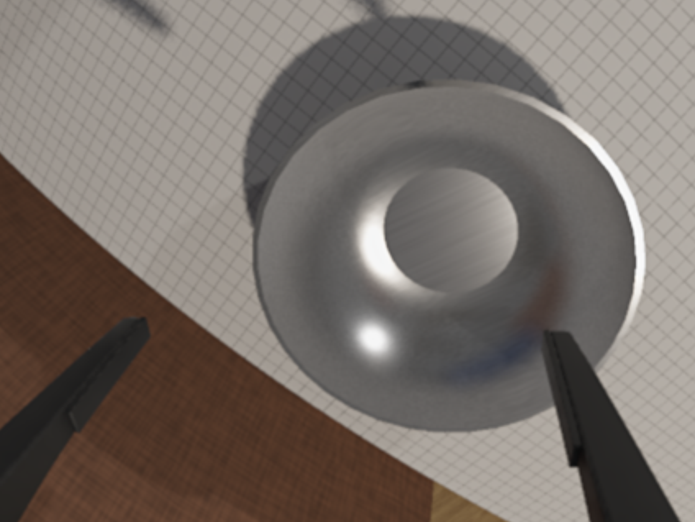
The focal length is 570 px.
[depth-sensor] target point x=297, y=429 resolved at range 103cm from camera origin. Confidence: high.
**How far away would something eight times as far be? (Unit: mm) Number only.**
8240

